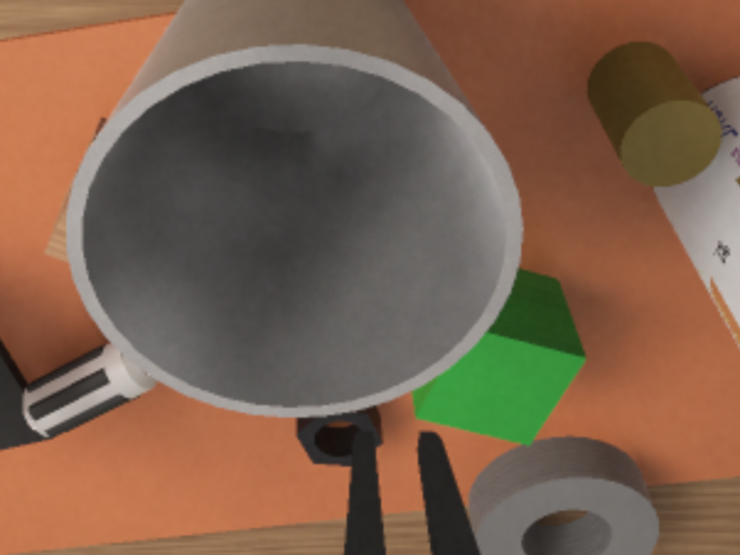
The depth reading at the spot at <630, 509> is 36.2 cm.
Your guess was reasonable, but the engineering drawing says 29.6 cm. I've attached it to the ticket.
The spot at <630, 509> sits 29.6 cm from the camera.
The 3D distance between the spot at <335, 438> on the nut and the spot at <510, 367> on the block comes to 6.9 cm.
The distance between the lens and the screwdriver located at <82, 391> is 25.6 cm.
